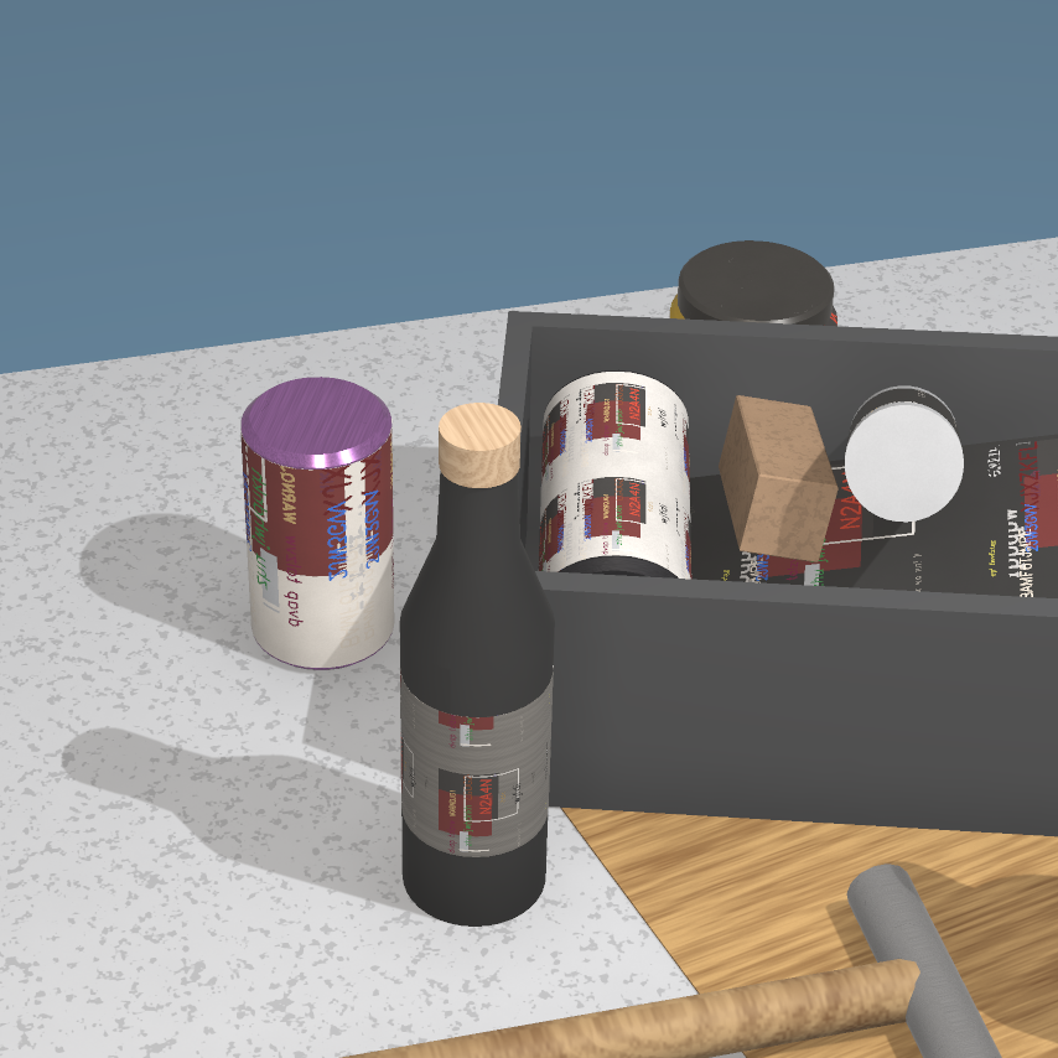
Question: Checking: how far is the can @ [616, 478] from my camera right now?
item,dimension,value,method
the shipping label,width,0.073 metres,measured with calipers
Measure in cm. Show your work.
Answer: Real size ≈ 6.5 cm
Opposite edges: (542, 474), (689, 474)
Size in pixels = 689 - 542 = 147 px
Focal length ≈ 2760 px
Distance from the camera = focal length × real size / size in pixels = 2760 × 6.5 / 147 = 122.0 cm
